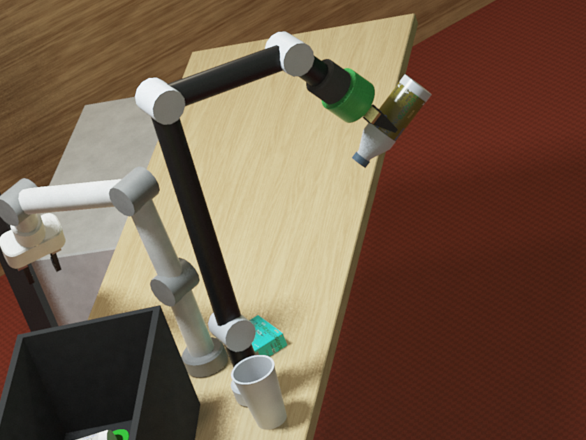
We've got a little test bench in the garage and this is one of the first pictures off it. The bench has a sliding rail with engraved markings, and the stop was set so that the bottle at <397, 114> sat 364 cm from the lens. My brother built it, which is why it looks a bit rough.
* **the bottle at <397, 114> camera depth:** 364 cm
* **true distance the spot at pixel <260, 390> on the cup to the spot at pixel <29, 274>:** 59 cm
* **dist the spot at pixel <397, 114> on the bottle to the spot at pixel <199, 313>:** 46 cm
